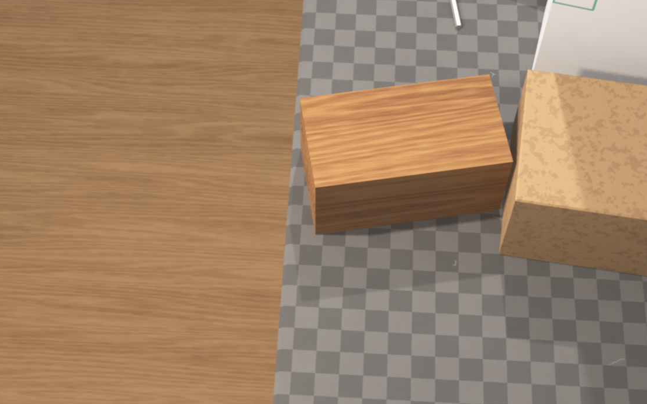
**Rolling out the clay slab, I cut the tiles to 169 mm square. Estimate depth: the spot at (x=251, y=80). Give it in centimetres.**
Depth: 175.4cm.

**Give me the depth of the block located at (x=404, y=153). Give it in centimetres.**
The camera is 56.3cm from the block located at (x=404, y=153).

